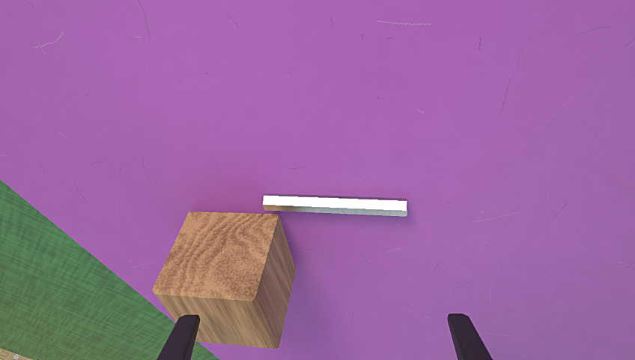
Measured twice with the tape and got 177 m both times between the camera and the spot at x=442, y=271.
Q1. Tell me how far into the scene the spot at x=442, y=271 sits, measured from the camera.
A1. 177 m can't be right. It looks like about 177 mm.

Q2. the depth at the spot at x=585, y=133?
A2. Looks like 121 mm.

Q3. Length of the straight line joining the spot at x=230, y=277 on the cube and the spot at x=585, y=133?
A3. I'd say 117 mm.

